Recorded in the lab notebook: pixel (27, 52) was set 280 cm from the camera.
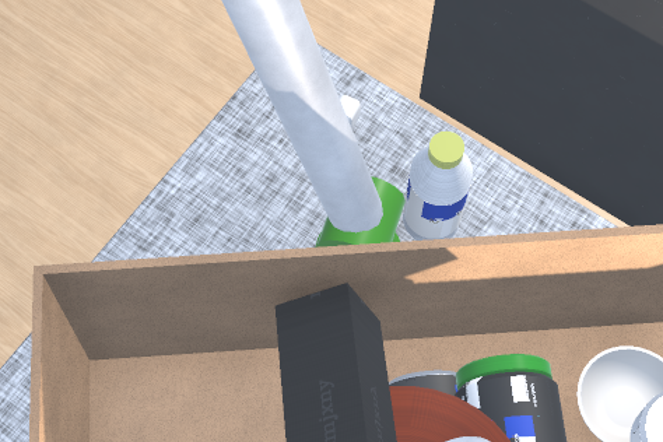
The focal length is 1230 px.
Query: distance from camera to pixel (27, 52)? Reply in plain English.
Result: The depth of pixel (27, 52) is 280 cm.
